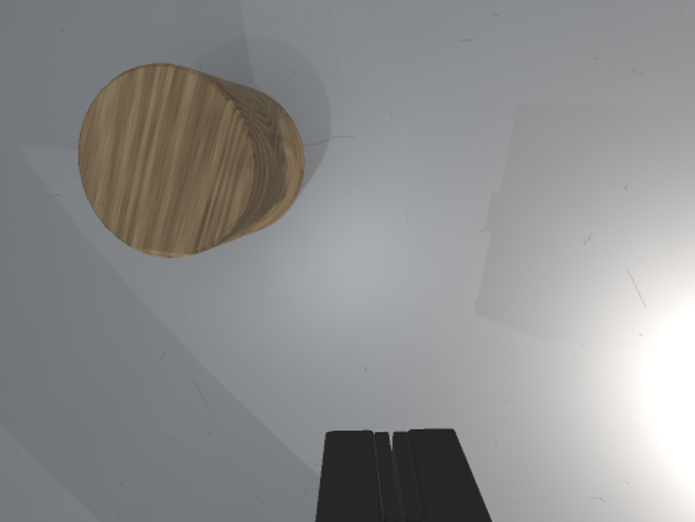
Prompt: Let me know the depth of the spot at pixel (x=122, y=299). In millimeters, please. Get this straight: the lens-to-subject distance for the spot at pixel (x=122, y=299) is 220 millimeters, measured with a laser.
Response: 220

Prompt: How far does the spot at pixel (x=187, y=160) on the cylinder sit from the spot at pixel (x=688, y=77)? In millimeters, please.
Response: 148

